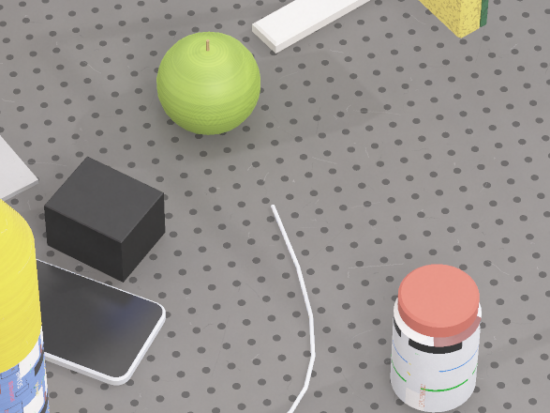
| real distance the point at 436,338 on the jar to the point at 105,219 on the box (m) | 0.3 |
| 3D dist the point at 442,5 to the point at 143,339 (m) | 0.3 |
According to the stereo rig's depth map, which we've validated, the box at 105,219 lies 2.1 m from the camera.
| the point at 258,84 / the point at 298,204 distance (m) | 0.1 |
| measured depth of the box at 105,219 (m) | 2.1 |
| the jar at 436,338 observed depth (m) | 2 |
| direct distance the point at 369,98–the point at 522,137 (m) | 0.1 |
